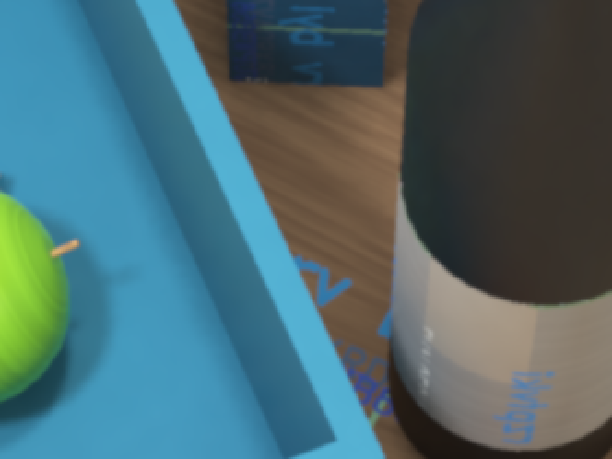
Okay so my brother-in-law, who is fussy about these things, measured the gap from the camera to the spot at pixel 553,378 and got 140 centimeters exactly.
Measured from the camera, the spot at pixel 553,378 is 140 centimeters away.
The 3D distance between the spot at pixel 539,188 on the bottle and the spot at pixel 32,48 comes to 45 centimeters.
